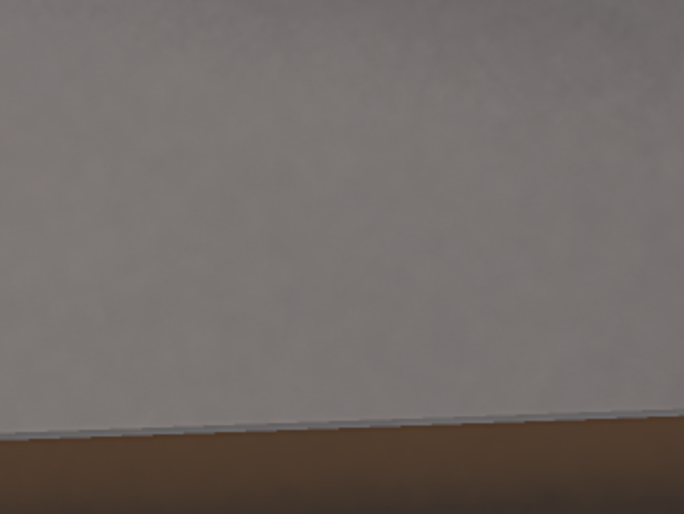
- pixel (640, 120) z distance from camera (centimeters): 42
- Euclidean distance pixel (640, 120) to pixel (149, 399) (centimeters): 11
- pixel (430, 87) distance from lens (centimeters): 43
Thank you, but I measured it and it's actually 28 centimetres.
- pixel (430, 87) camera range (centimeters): 28
